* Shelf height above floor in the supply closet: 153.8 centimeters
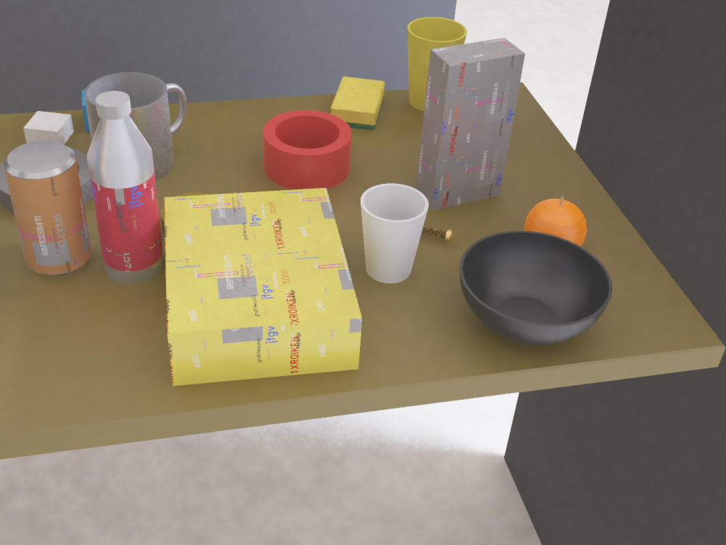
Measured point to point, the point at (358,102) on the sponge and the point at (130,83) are 28.9 centimeters apart.
